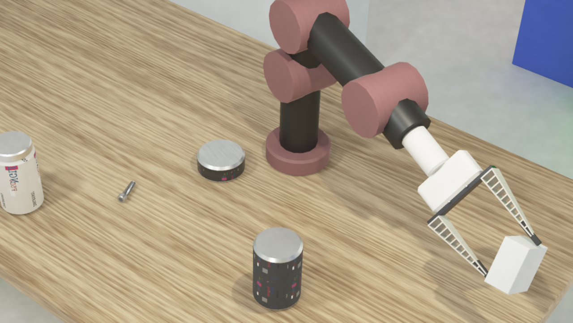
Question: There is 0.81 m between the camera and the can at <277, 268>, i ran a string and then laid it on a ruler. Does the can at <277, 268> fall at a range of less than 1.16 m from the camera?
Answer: yes

